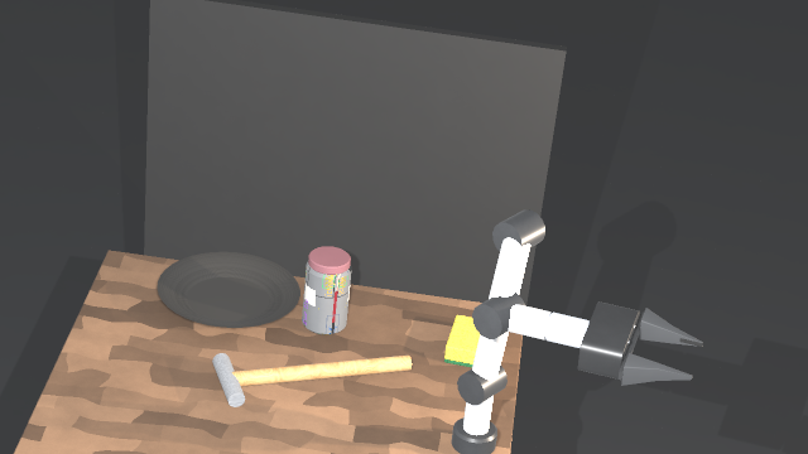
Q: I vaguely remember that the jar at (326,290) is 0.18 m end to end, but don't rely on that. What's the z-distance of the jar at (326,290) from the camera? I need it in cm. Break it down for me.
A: Real size: about 14.5 cm
Opposite edges: (322, 334), (330, 246)
Size in pixels = sqrt((330 - 322)^2 + (334 - 246)^2) = 88 px
Focal length: about 1940 px
Depth = focal length * real size / size in pixels = 1940 * 14.5 / 88 = 319.7 cm
